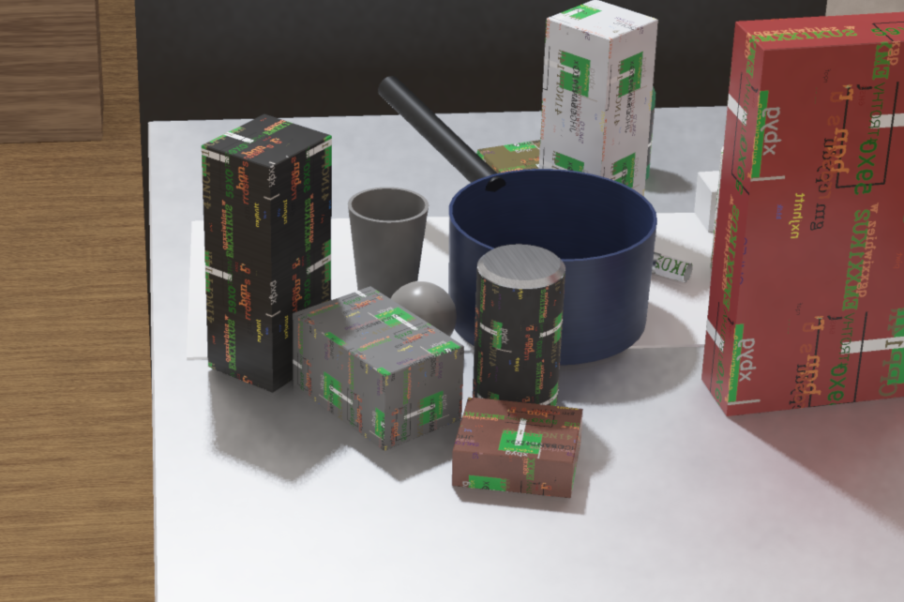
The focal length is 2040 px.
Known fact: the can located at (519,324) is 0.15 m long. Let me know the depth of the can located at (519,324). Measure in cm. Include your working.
Real span = 15.0 cm (from the question)
Edge pixels: (513, 401), (522, 244)
Span in the image = √((522 - 513)² + (401 - 244)²) = 157 px
Distance = focal length · real span / span in the image = 2040 · 15.0 / 157 = 194.9 cm
